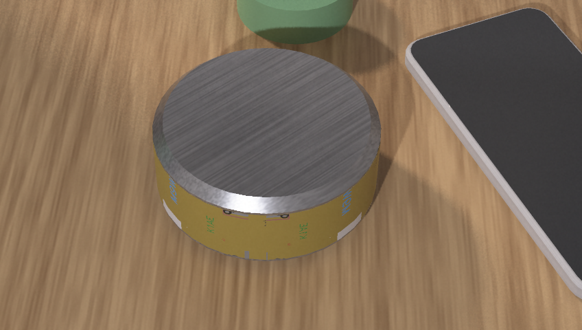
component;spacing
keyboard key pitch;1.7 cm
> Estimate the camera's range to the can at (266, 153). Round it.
43 cm.
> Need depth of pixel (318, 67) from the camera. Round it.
46 cm.
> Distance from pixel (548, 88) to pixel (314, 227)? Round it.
13 cm.
